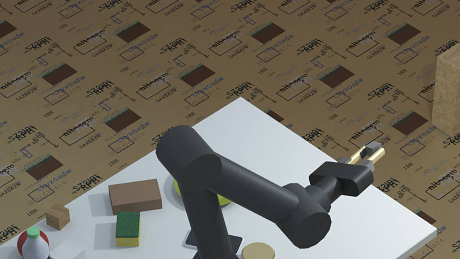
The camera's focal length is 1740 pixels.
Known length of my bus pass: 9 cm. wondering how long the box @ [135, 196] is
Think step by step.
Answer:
Distance from the camera ≈ 449.3 cm
Endpoints: (110, 200), (160, 193)
Apparent span = sqrt((160 - 110)^2 + (200 - 193)^2) = 50 px
Real span = distance from the camera * apparent span / focal length = 449.3 * 50 / 1740 = 12.9 cm
